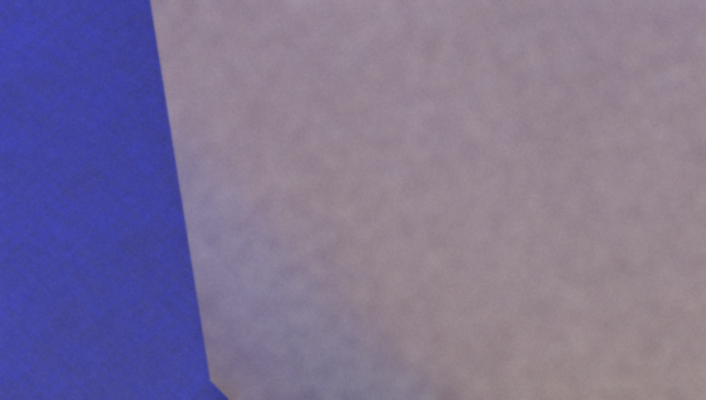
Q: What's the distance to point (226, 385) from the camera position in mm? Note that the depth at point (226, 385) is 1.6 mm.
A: That 1.6 mm doesn't fit this picture. I'd estimate 416 mm.
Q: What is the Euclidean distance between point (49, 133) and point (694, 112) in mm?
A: ~290 mm
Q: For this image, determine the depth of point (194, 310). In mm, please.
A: Approximately 436 mm.
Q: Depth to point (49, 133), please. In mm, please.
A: 471 mm, roughly.
